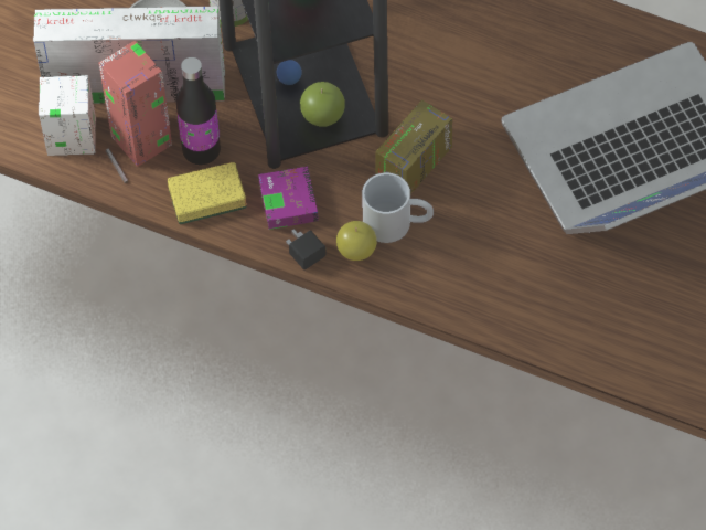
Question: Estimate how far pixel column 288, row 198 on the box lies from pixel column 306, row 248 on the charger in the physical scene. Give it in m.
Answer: 0.1 m

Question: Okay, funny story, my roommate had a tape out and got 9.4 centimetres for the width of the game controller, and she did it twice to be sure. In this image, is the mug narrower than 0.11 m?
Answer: yep

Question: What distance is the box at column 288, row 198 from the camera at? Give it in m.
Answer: 4.38 m

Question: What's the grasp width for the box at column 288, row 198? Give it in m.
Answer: 0.08 m

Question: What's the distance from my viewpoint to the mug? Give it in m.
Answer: 4.4 m

